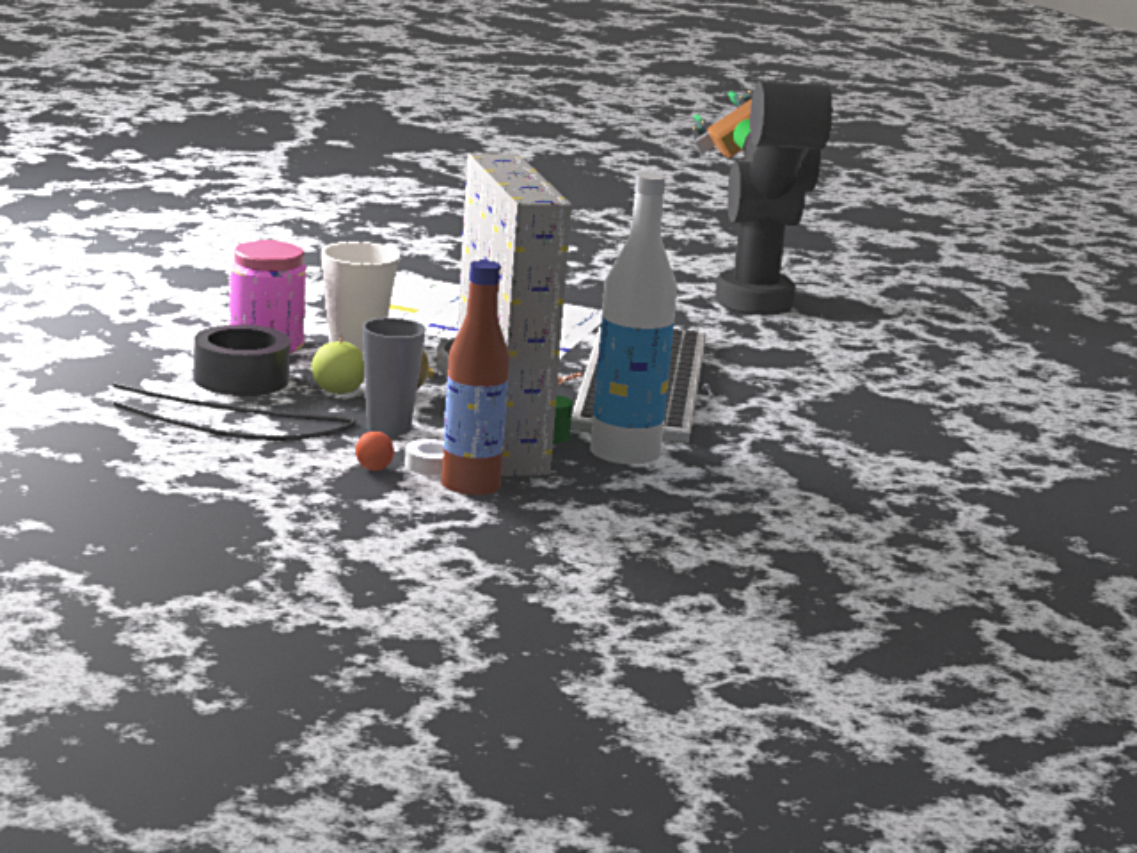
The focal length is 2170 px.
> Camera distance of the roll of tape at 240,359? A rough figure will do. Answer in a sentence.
I'd estimate 2.4 m.
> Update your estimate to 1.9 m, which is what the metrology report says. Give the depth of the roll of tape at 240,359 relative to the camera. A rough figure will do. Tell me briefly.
1.9 m from the camera.
